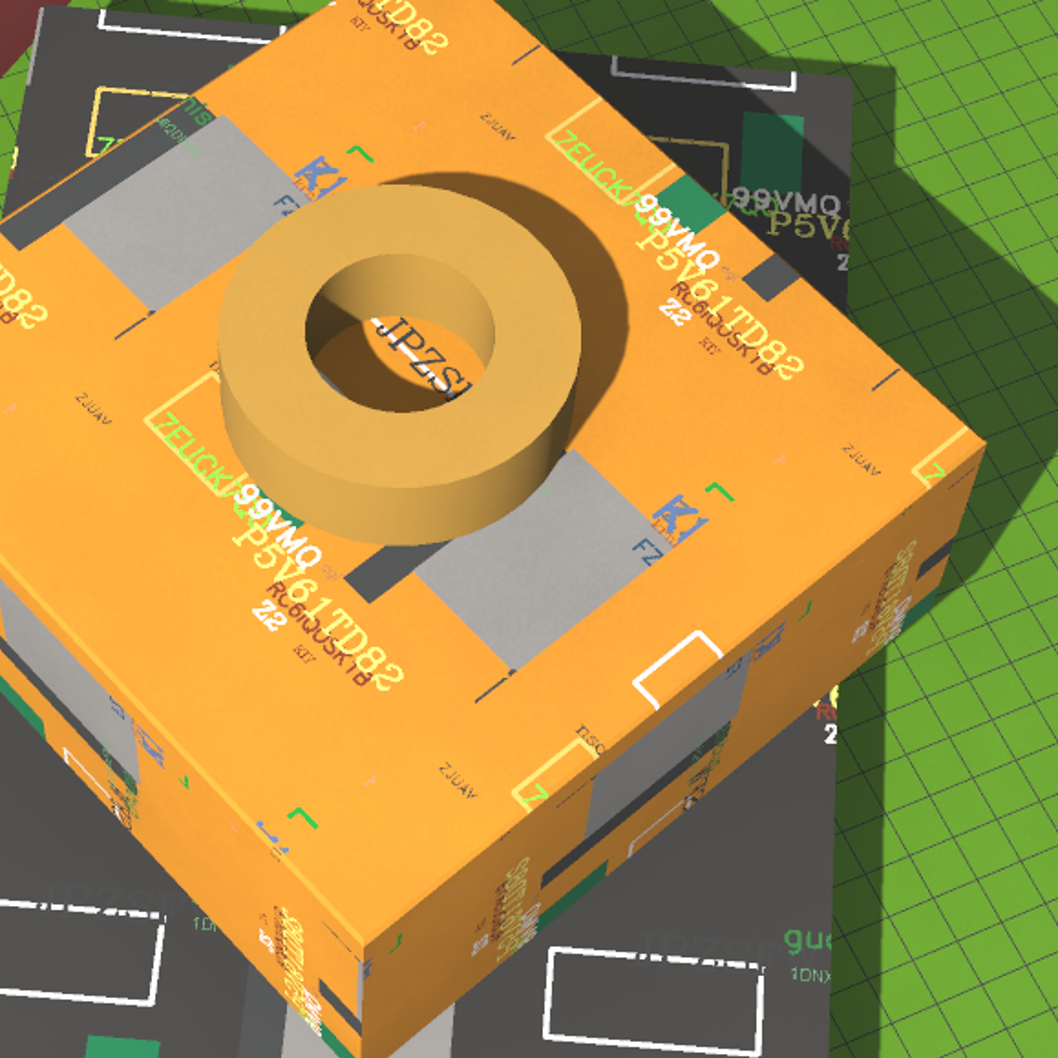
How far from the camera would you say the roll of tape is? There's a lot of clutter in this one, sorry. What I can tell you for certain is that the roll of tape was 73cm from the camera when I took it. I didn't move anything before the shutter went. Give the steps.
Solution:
Depth ~ 73.0 cm (your figure)
There's nothing to calculate: the depth is 73.0 cm.
